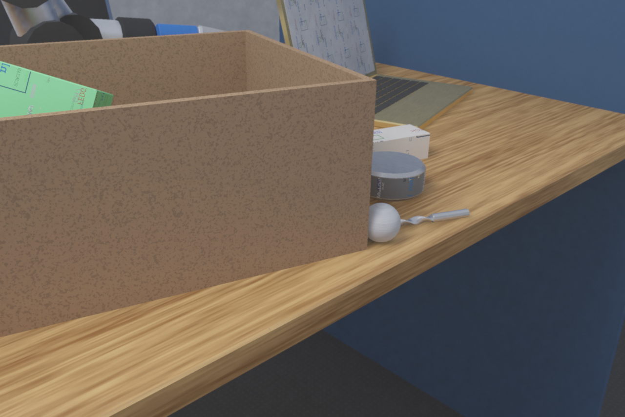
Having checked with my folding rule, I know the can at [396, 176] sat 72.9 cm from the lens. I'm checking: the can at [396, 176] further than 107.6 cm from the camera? no
